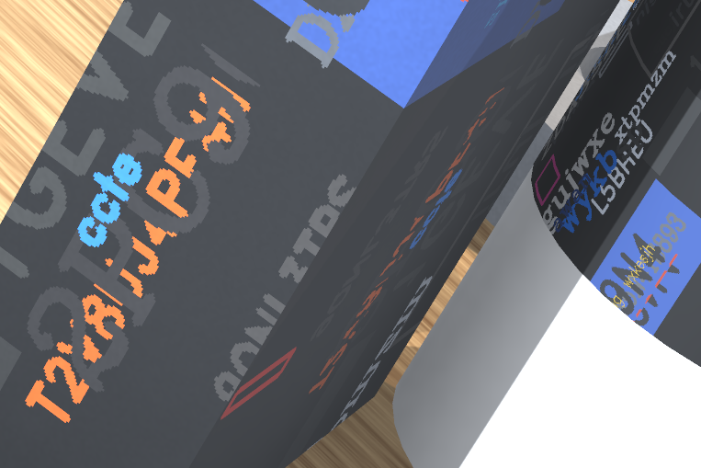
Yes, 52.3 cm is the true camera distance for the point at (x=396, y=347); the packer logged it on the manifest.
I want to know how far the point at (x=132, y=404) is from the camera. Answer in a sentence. The depth is 44.9 cm.
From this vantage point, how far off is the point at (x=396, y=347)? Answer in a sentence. The camera is 52.3 cm from the point at (x=396, y=347).
